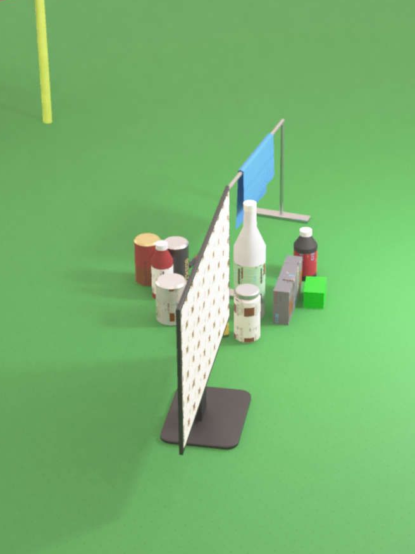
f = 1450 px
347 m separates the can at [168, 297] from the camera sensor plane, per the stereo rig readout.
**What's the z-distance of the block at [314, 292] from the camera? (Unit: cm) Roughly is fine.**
356 cm.

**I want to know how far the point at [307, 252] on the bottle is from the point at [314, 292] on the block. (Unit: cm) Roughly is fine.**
14 cm.

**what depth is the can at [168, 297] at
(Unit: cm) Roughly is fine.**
About 347 cm, going by the photo. Is 347 m a typo?

